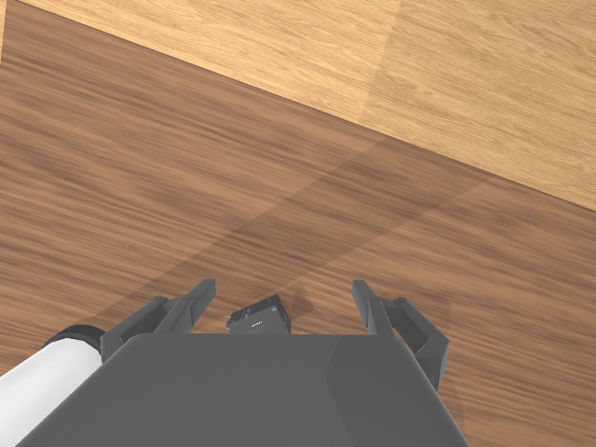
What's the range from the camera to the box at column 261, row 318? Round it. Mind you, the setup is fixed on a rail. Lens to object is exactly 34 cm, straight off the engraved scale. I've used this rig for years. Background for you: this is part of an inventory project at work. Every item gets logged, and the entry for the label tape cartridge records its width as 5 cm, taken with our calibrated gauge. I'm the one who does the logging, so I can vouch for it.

34 cm

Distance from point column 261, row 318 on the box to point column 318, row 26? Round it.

156 cm

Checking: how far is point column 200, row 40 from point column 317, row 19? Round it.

65 cm

